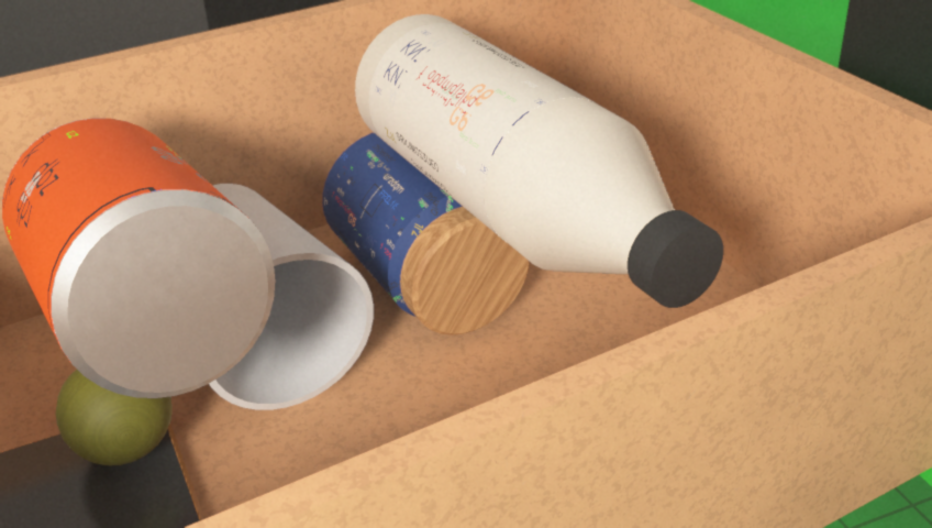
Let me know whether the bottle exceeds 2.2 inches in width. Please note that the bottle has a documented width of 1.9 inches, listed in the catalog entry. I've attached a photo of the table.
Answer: No.
